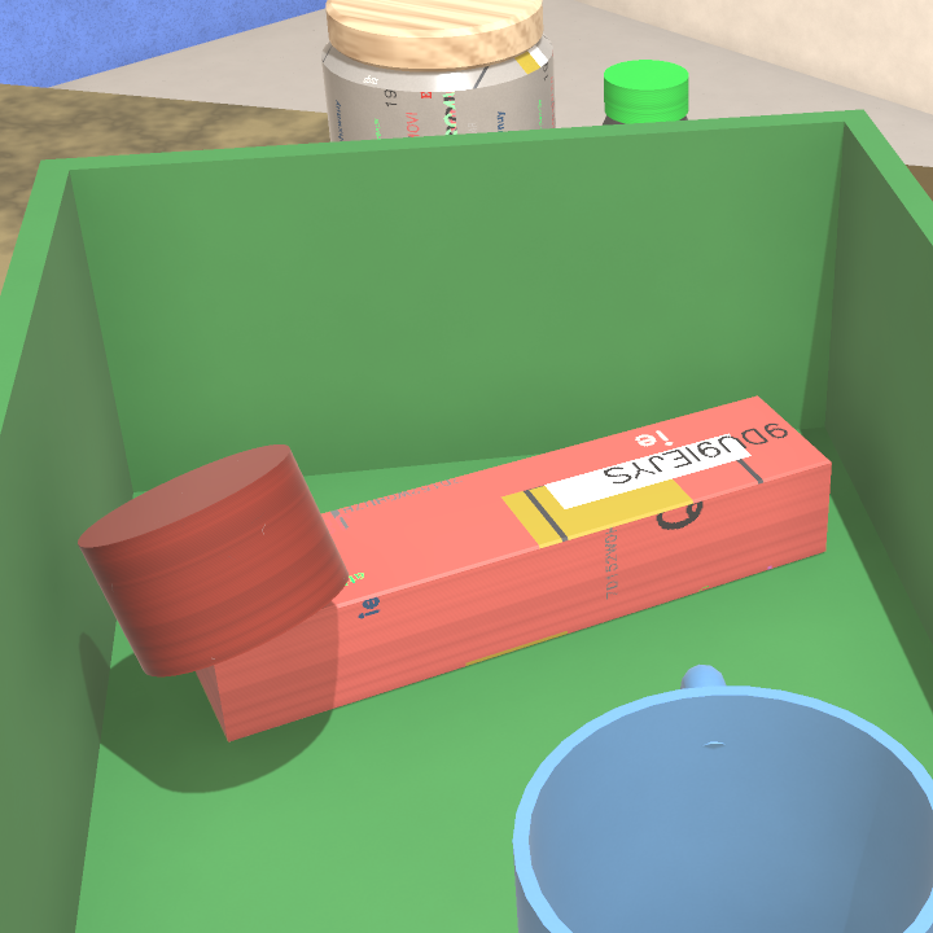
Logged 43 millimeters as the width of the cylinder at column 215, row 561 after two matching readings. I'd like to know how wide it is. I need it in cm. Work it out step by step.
Actual span = 4.3 cm (given)
Answer: 4.3 cm
